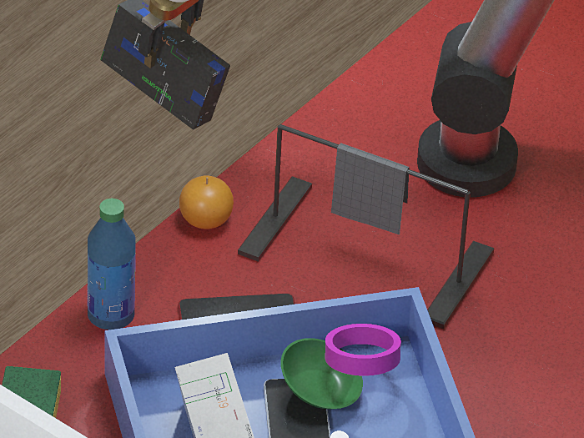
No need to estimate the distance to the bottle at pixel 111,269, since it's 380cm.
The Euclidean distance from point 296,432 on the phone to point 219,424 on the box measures 11cm.
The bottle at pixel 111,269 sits 380cm from the camera.
